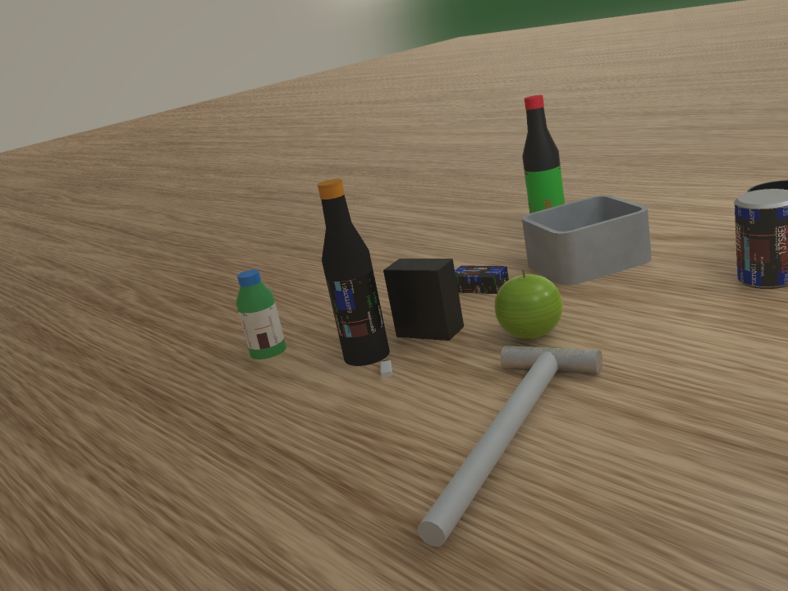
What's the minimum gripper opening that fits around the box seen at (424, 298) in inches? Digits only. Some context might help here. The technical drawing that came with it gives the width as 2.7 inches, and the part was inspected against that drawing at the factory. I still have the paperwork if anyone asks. 2.7
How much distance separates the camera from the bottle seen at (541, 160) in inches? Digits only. 38.5
